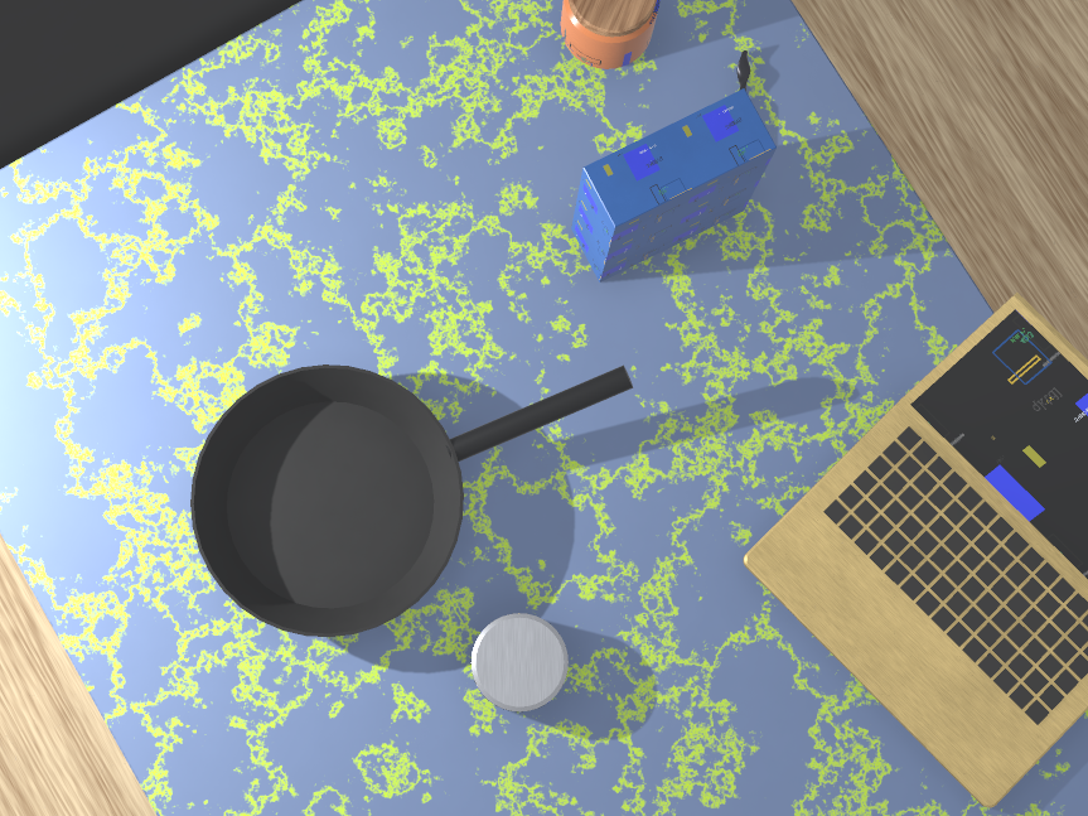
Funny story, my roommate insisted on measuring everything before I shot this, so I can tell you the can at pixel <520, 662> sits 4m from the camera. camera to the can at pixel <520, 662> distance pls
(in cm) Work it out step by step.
Distance from the camera ≈ 400.0 cm (your figure)
Answer: 400.0 cm
